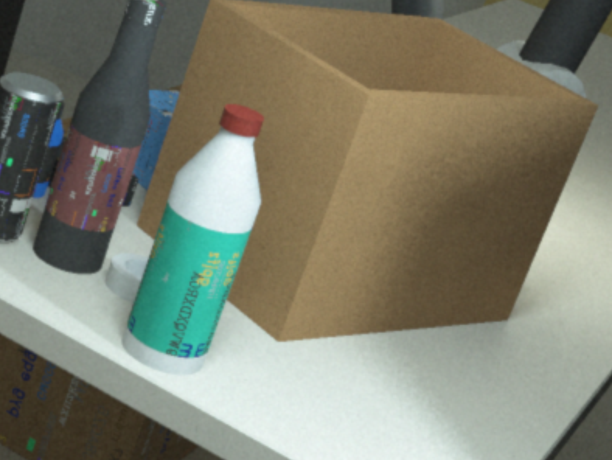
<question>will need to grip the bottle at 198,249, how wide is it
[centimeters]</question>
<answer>~6.4 centimetres</answer>
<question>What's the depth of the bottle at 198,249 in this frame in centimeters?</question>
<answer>~117.6 centimetres</answer>
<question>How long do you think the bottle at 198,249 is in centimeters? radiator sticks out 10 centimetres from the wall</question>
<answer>~20.7 centimetres</answer>
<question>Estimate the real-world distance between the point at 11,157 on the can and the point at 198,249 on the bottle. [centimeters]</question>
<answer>~20.3 centimetres</answer>
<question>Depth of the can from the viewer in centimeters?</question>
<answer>~130.3 centimetres</answer>
